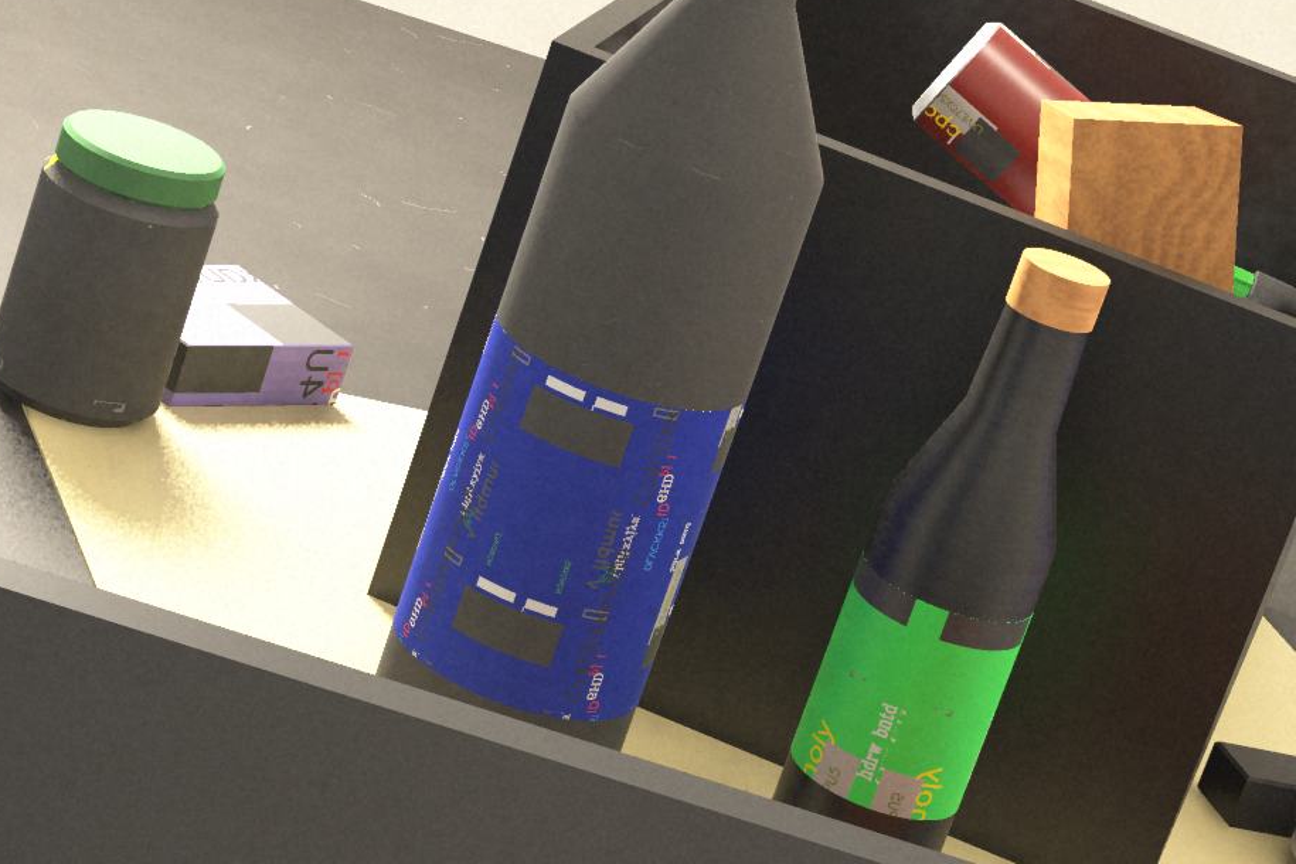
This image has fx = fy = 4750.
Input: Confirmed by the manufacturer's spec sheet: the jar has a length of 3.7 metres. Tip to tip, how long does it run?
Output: I think there's been a mix-up: it looks like 0.12 metres, not 3.7 metres.
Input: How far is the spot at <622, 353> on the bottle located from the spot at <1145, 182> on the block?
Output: about 0.24 metres
